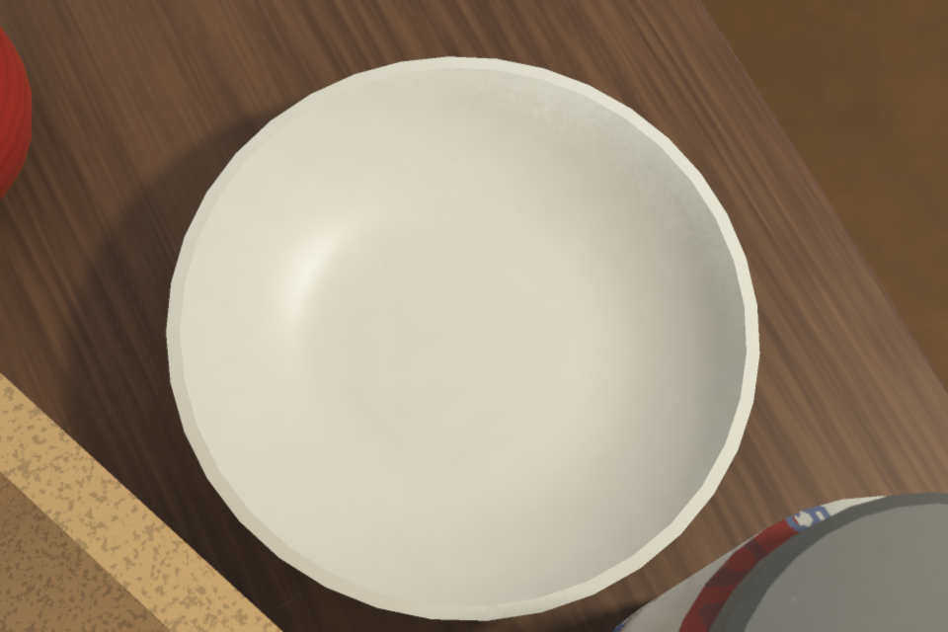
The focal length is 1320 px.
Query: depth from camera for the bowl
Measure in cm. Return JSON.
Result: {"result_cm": 32}
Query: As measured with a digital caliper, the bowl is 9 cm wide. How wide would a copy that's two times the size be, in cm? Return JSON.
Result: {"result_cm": 18}
